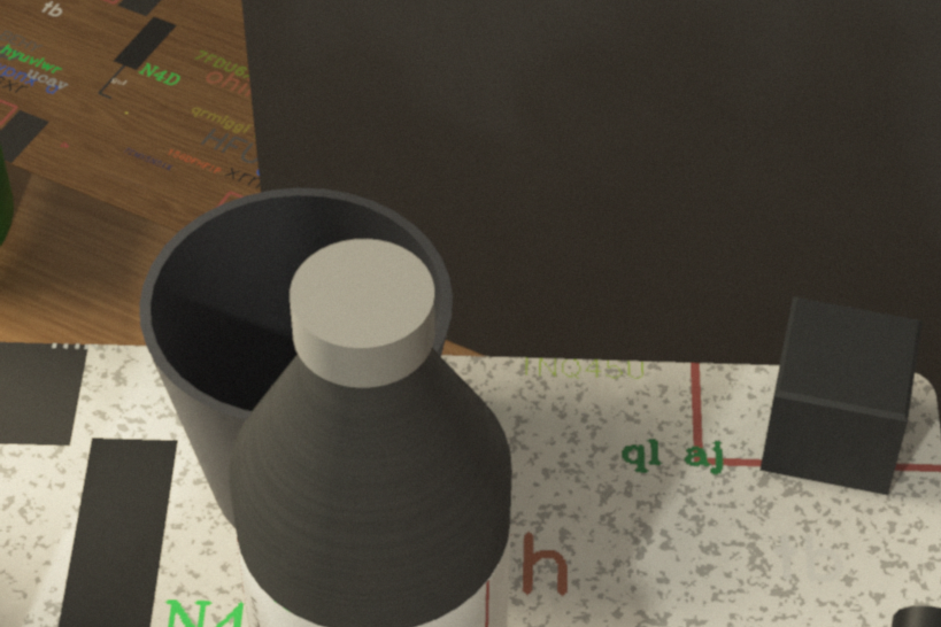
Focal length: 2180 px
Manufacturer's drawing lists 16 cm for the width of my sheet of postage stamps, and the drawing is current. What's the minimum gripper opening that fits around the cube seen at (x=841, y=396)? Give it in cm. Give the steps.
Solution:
Depth ≈ 64.8 cm
Opposite edges: (775, 383), (909, 409)
Size in the image = √((909 − 775)² + (409 − 383)²) = 136 px
True size = depth × size in the image / focal length = 64.8 × 136 / 2180 = 4.0 cm
